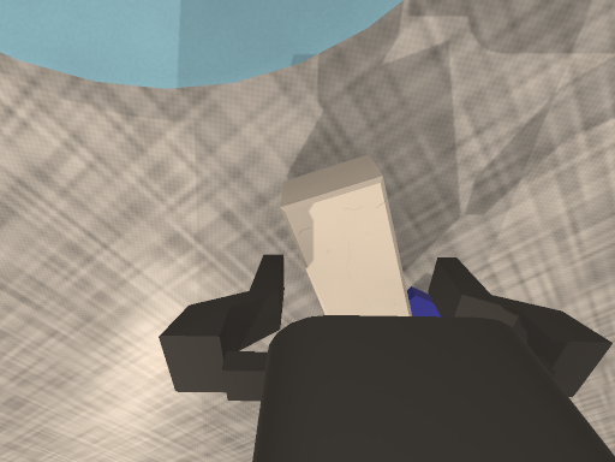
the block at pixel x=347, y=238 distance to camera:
4.2 inches
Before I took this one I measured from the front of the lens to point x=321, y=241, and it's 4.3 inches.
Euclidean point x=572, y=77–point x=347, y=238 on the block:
3.9 inches
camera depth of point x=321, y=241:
4.3 inches
